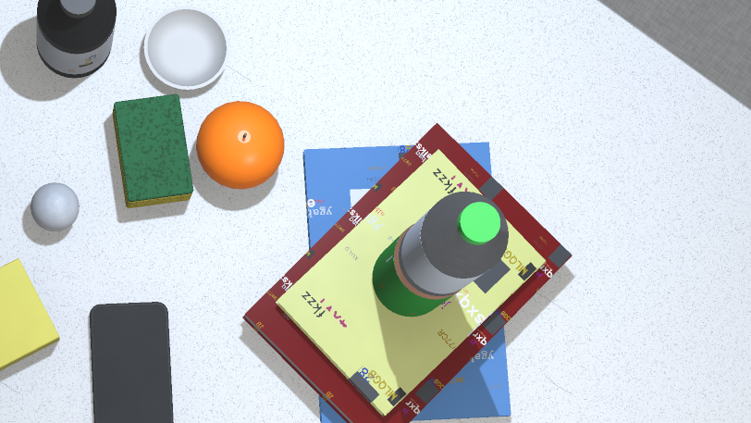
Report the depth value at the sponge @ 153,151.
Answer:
Maybe 1.92 m.
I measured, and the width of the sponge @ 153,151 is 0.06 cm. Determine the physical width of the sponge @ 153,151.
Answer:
Roughly 0.06 m. The 0.06 cm figure must have the wrong number or unit.
